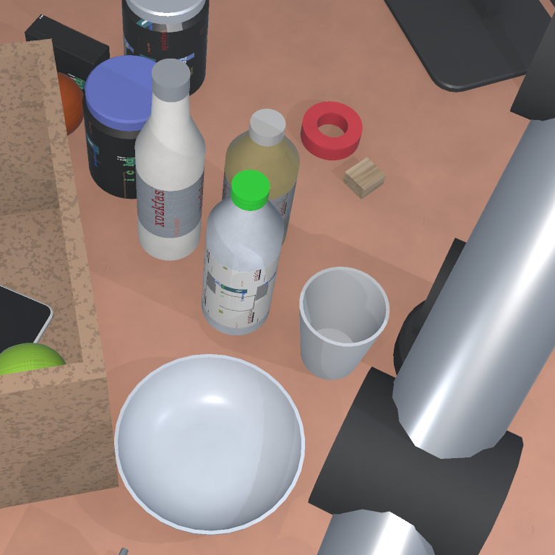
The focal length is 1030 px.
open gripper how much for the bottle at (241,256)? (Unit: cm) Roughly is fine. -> 6 cm
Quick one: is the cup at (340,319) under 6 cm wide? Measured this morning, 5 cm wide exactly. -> Yes
